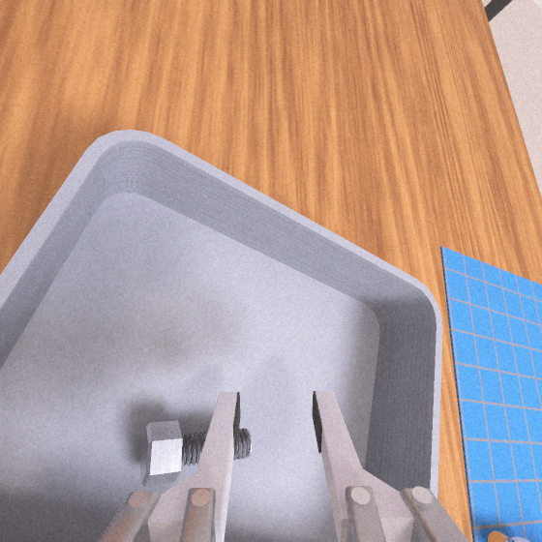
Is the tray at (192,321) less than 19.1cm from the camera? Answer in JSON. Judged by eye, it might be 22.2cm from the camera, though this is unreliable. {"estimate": true}
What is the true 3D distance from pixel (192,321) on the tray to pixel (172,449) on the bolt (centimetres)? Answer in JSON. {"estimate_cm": 5.5}
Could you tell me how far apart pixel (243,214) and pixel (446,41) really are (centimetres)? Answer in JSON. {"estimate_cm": 40.3}
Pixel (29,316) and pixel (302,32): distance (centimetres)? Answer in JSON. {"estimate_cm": 27.9}
